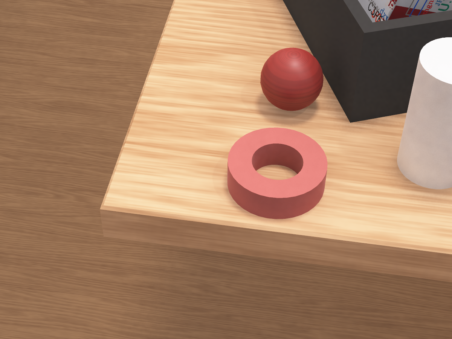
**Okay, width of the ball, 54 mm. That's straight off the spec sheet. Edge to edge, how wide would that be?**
54 mm.

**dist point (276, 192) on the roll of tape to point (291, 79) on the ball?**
116 mm.

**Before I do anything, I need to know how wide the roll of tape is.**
78 mm.

